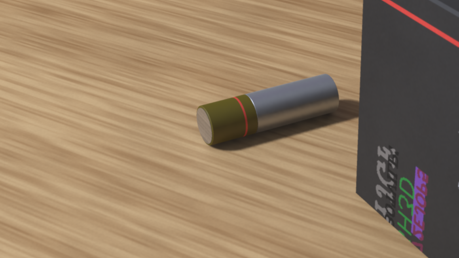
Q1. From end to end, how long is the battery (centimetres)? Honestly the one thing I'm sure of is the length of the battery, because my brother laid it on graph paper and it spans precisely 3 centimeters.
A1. 3 centimeters

